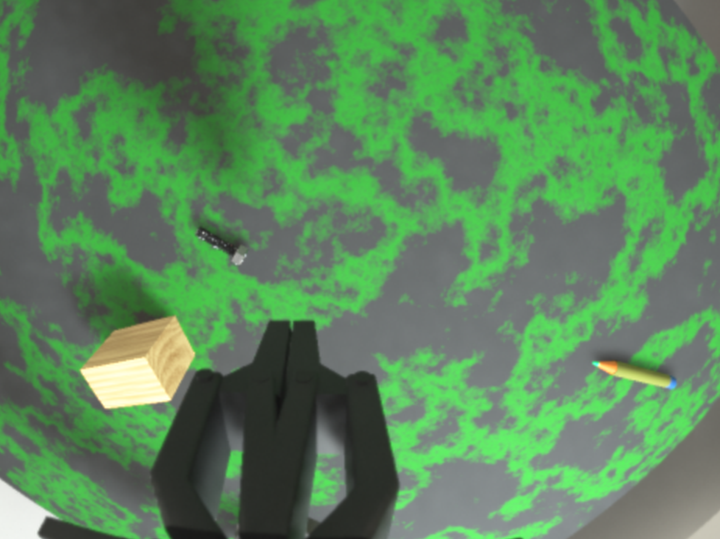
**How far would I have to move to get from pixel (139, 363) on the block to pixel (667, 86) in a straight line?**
From pixel (139, 363) on the block to pixel (667, 86) it is 12.8 inches.

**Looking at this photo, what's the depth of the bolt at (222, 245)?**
The distance from the camera to the bolt at (222, 245) is 7.1 inches.

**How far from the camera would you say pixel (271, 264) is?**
Pixel (271, 264) sits 7.6 inches from the camera.

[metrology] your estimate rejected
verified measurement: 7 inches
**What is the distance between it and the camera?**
The range from the camera to pixel (271, 264) is 7 inches.

